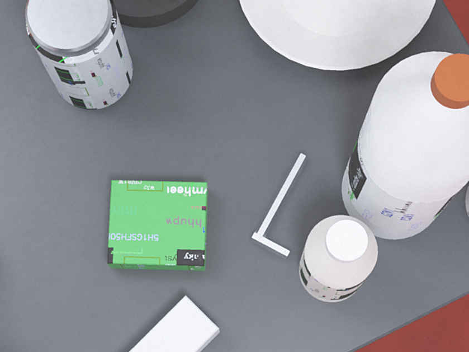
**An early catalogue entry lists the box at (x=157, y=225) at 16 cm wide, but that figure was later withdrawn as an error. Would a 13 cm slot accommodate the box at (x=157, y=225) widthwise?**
yes

